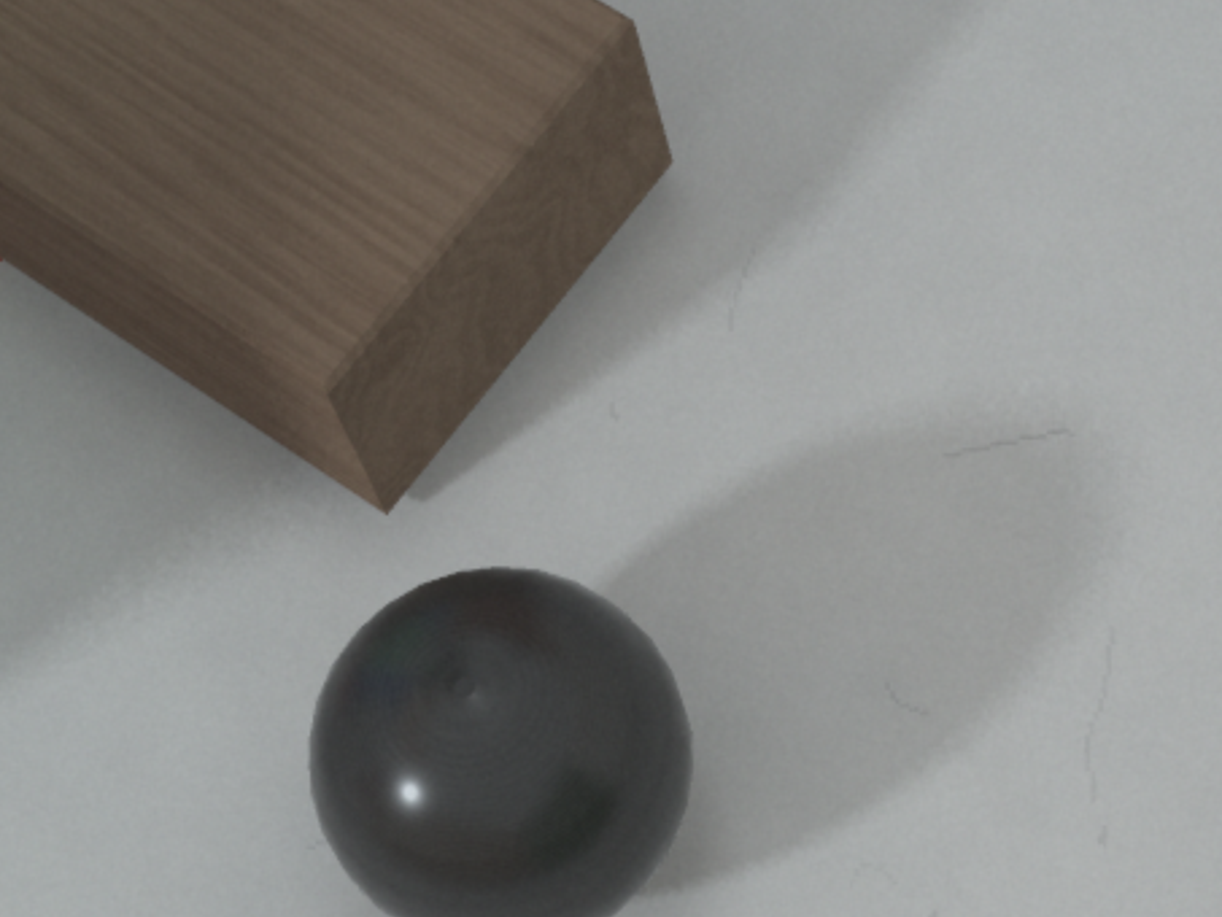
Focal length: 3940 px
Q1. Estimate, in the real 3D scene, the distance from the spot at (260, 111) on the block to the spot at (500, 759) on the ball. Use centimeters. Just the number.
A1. 8.3

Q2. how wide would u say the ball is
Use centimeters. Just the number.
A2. 3.9

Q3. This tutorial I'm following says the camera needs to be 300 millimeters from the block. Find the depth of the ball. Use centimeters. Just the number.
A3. 38.8

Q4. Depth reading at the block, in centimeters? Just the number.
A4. 42.3

